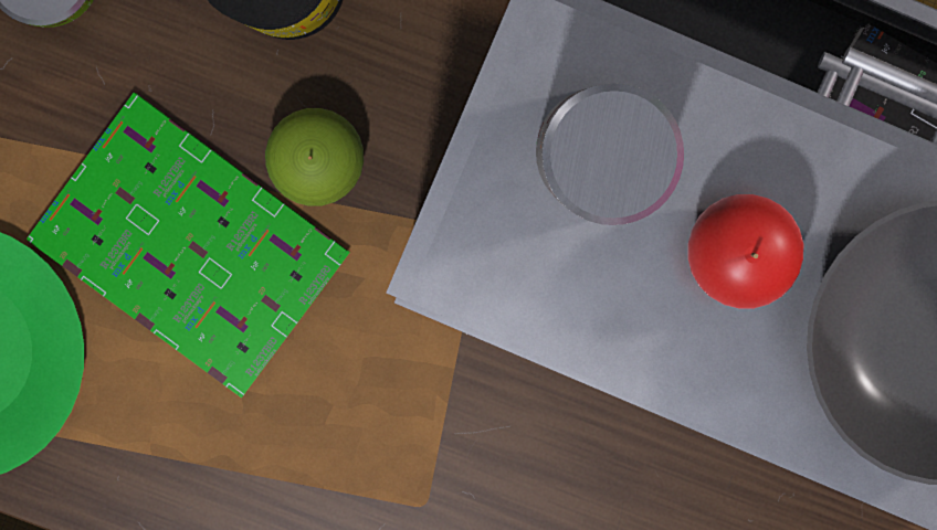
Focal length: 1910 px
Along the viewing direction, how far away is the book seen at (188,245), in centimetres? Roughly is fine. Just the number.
152

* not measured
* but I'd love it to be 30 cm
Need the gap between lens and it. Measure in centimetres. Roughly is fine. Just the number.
152

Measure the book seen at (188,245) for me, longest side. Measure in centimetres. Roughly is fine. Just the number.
21

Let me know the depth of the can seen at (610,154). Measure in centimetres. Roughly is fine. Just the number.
99

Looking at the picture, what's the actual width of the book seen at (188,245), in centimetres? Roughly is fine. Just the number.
14

